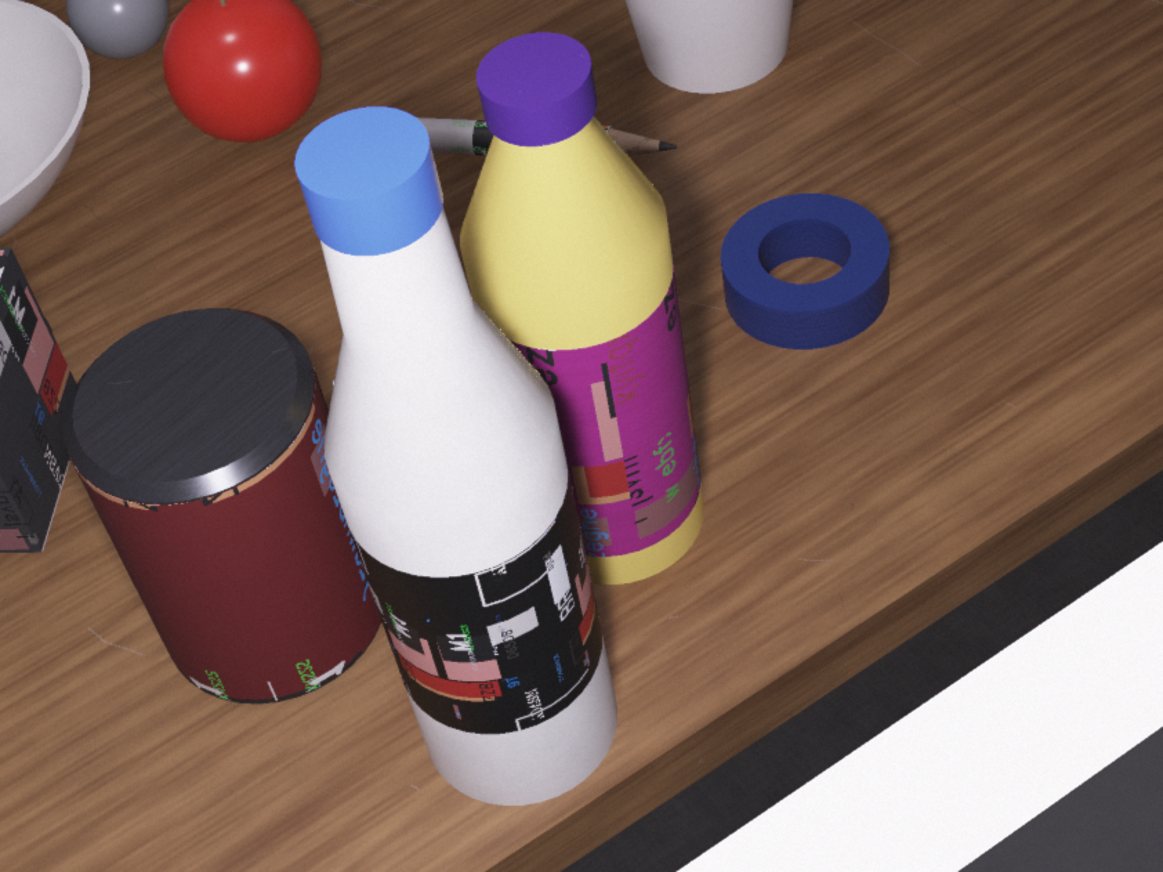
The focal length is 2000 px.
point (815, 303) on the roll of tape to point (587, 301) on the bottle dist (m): 0.16
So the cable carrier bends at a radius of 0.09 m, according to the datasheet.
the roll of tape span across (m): 0.06
